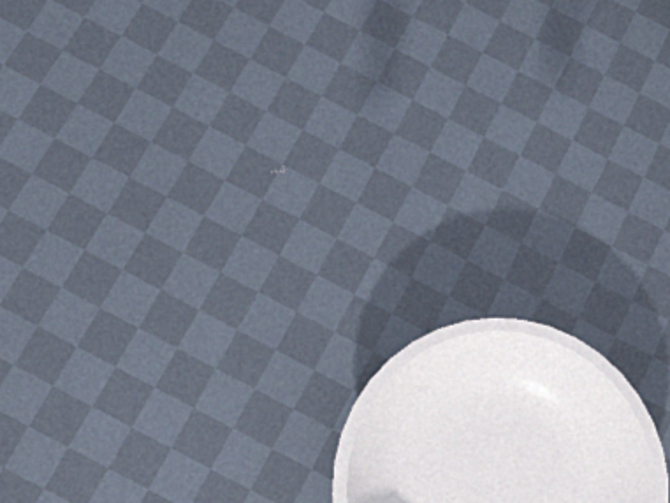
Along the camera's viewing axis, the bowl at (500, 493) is 21cm out.
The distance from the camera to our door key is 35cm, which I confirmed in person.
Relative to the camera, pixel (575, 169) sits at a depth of 23.3cm.
